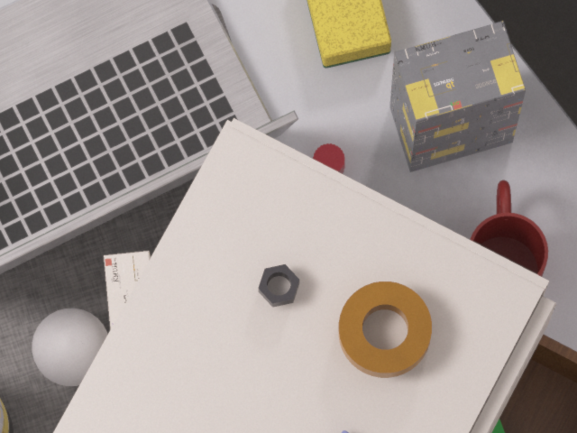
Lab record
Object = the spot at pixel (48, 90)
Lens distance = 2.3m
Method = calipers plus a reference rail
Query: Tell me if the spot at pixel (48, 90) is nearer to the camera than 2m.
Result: No
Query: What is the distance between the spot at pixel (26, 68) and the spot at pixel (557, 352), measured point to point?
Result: 0.6m
